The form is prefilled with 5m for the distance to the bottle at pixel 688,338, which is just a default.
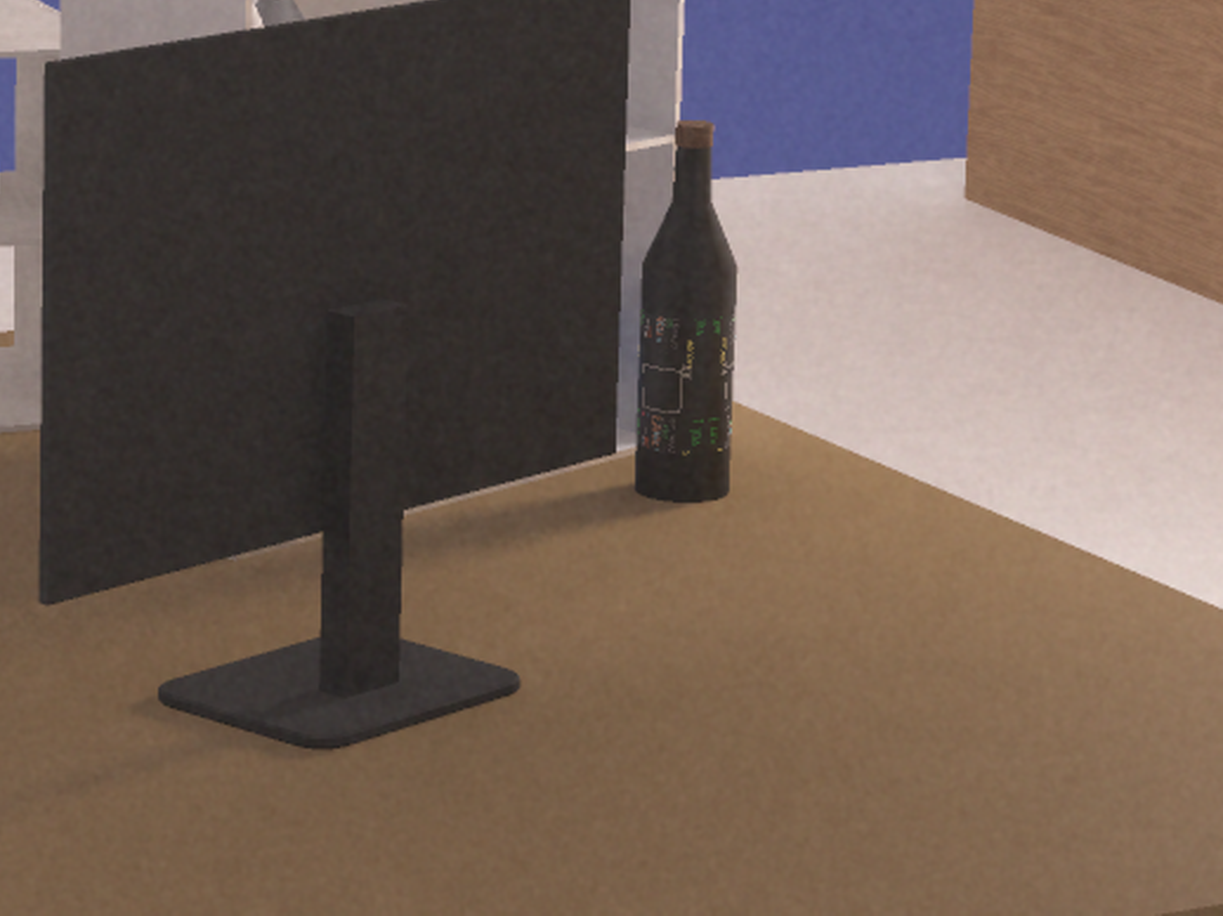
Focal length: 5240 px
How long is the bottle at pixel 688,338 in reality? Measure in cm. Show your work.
Depth ≈ 416.3 cm
Opposite edges: (681, 502), (694, 122)
Span in pixels = √((694 - 681)² + (502 - 122)²) = 380 px
Physical span = depth · span in pixels / focal length = 416.3 · 380 / 5240 = 30.2 cm
